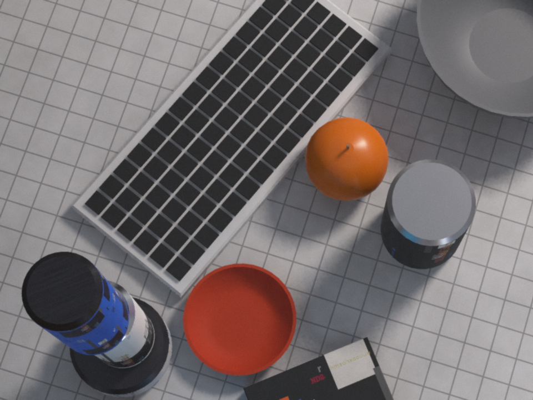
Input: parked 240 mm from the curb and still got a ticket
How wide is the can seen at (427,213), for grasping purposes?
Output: 71 mm
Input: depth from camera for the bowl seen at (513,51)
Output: 1211 mm
